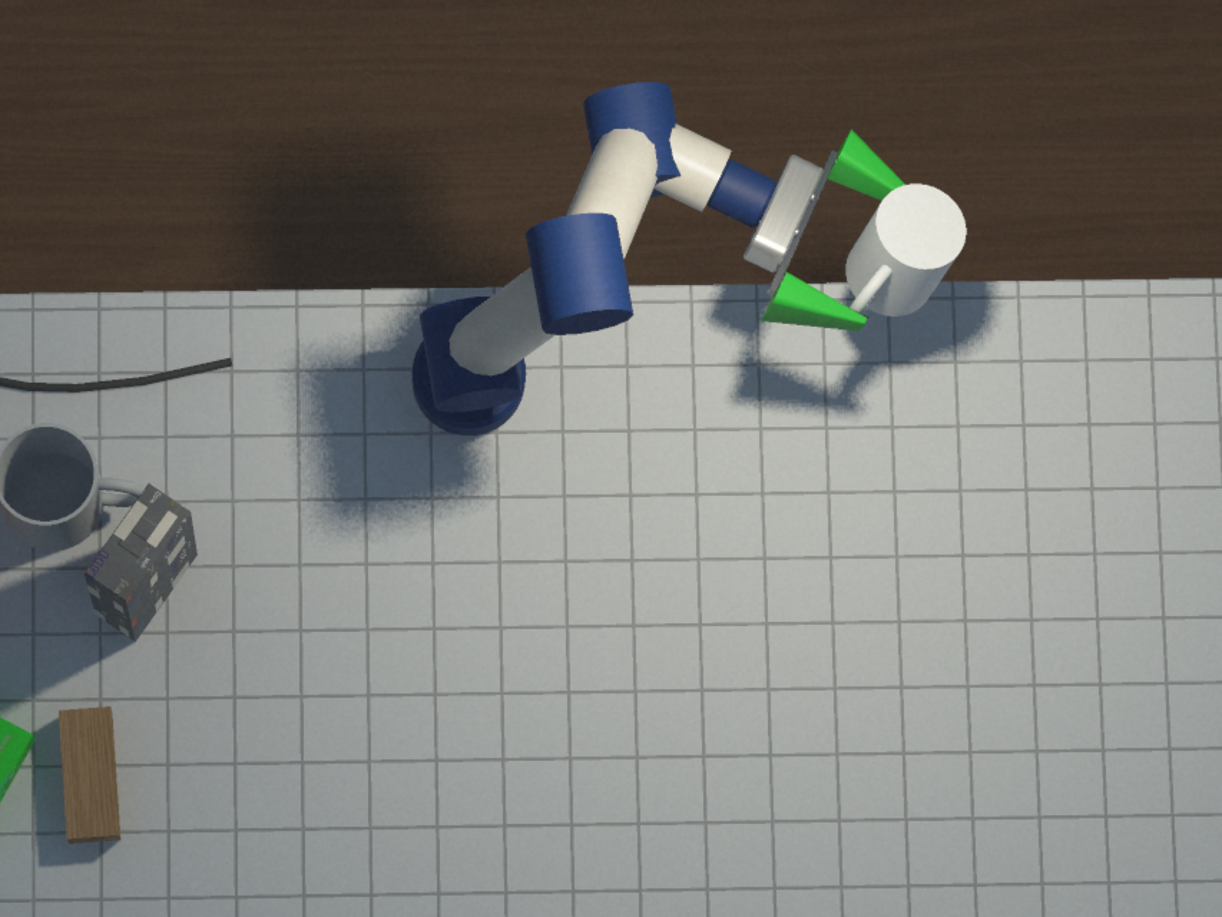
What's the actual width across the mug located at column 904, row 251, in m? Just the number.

0.07

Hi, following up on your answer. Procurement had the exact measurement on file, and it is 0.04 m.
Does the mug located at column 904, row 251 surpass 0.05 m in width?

no

